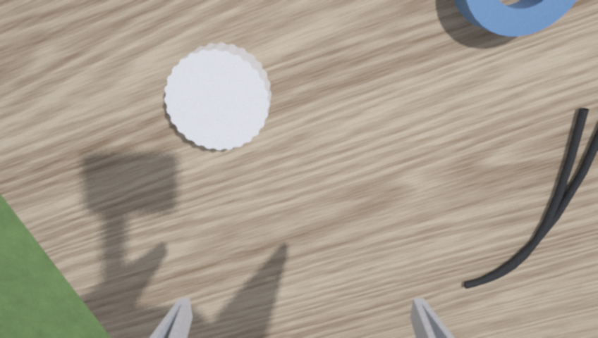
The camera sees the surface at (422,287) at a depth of 11.6 inches.
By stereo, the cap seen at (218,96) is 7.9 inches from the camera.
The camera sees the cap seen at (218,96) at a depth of 7.9 inches.
